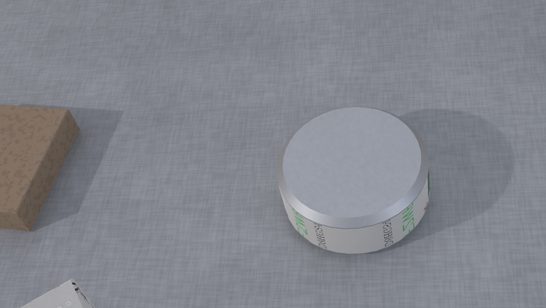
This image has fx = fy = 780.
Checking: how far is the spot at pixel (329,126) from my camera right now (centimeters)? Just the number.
45.2
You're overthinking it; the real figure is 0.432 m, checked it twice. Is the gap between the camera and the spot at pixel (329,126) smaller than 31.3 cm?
No
